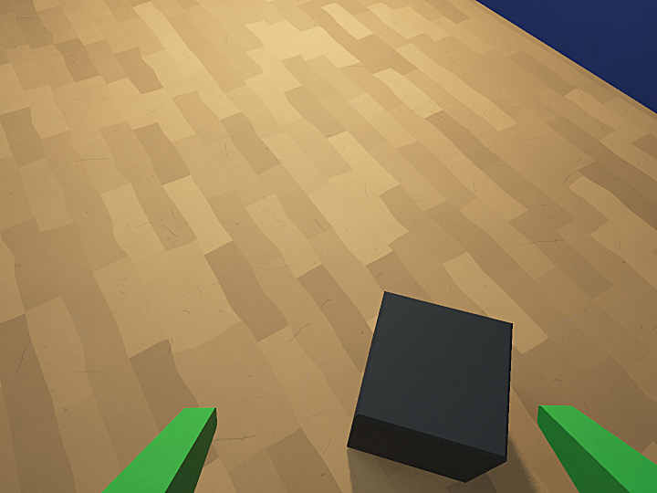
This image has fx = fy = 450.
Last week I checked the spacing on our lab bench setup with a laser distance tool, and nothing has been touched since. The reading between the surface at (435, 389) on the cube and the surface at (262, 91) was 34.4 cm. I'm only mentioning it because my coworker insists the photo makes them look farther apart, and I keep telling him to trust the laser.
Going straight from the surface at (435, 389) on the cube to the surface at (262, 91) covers 34.4 cm.
